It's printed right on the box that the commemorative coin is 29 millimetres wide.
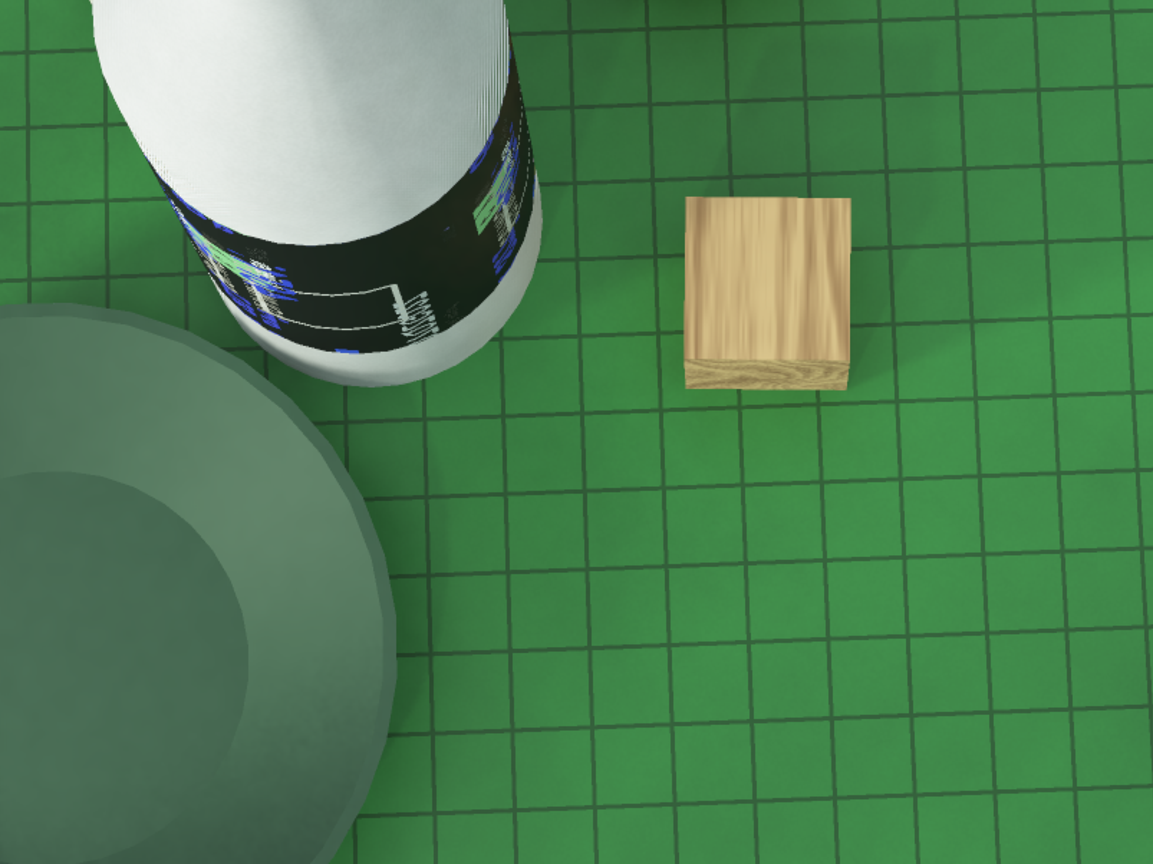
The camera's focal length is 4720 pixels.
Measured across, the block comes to 35 millimetres.
